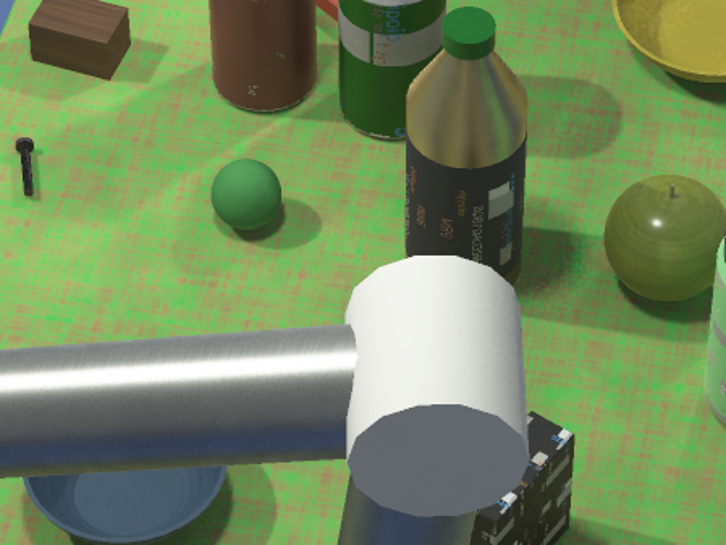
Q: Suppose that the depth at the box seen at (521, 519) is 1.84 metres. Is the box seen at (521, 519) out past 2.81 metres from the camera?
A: No.
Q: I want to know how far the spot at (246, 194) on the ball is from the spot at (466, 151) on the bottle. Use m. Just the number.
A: 0.17
